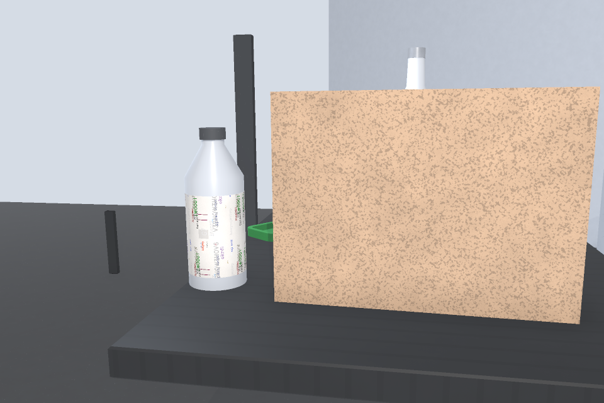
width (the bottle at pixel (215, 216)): 2.6 inches
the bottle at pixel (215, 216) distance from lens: 23.3 inches
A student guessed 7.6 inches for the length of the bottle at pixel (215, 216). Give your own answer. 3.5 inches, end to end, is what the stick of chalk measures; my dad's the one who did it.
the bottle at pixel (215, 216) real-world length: 7.2 inches
